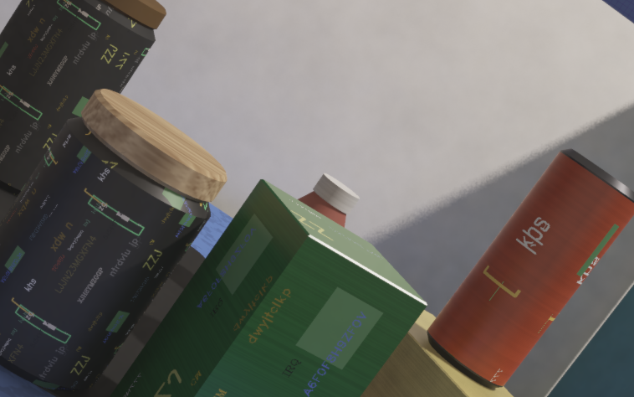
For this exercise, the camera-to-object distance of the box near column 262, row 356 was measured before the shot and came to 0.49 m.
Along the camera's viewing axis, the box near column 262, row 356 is 0.49 m out.
